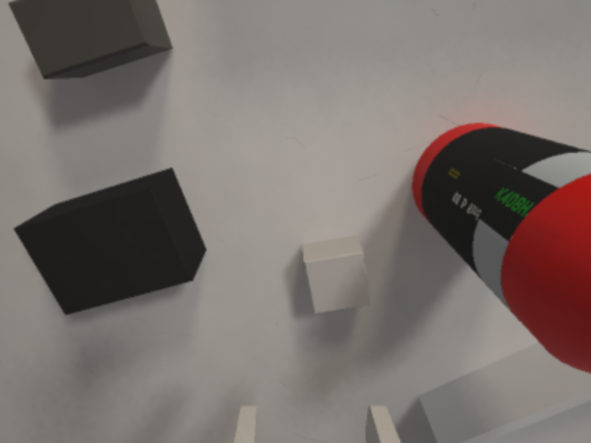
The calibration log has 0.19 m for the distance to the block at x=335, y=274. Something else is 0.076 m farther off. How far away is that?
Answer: 0.266 m.
